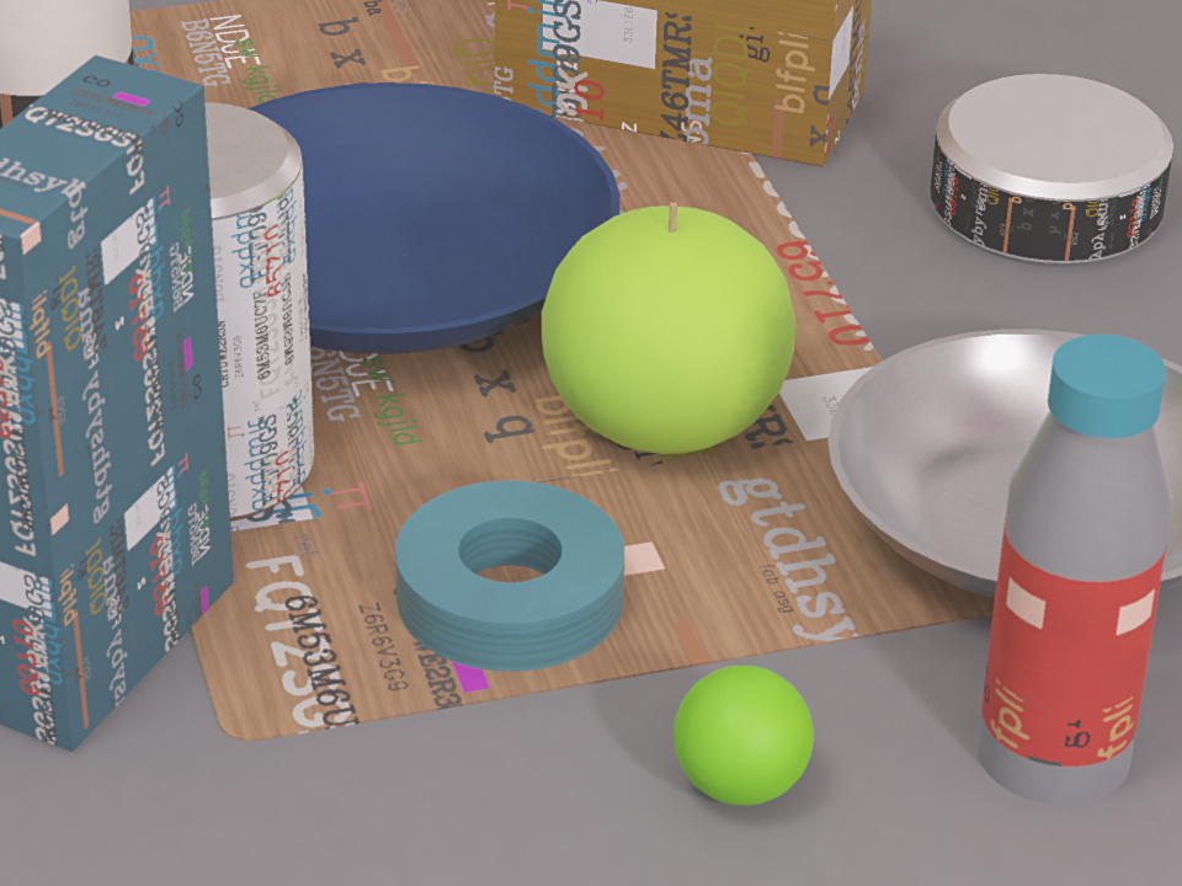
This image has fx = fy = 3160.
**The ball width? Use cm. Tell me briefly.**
Approximately 3.9 cm.

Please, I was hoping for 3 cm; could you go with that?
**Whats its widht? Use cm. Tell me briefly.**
3.9 cm wide.

